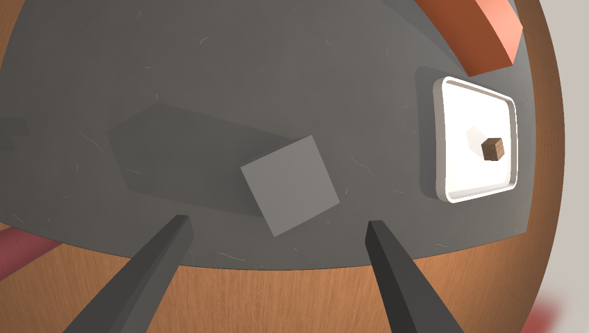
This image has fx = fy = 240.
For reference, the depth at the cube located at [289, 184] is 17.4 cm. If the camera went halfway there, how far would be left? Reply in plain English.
That comes to 8.7 cm.
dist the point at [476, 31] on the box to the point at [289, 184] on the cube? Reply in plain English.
It comes to 31.7 cm.
